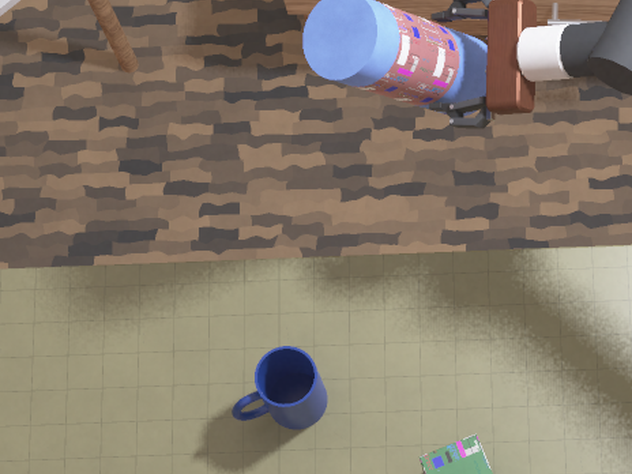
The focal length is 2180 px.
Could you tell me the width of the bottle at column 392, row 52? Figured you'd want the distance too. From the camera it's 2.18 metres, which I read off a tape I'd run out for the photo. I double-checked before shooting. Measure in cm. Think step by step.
Distance from the camera ≈ 218.0 cm (from the question)
Edge pixels: (384, 96), (409, 14)
Size in the image = √((409 - 384)² + (96 - 14)²) = 86 px
True size = distance from the camera × size in the image / focal length = 218.0 × 86 / 2180 = 8.6 cm
